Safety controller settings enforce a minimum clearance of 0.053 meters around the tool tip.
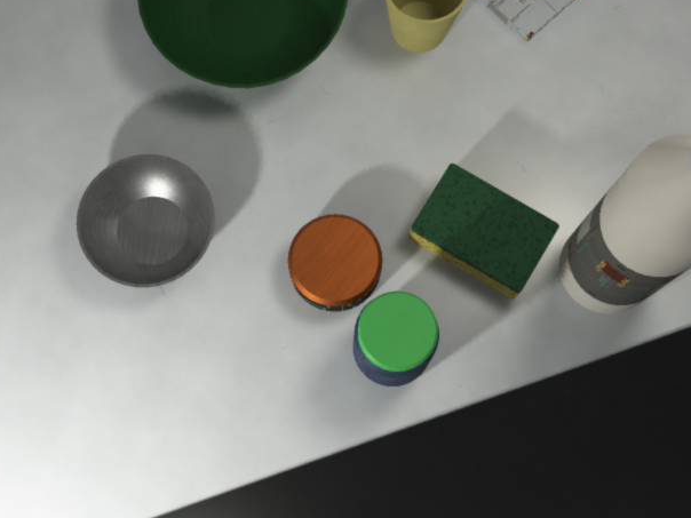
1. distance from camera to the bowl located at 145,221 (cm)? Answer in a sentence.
The camera depth at the bowl located at 145,221 is 98.3 cm.
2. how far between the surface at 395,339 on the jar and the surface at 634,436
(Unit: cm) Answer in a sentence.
Measured in 3D, the distance from the surface at 395,339 on the jar to the surface at 634,436 is 80.9 cm.
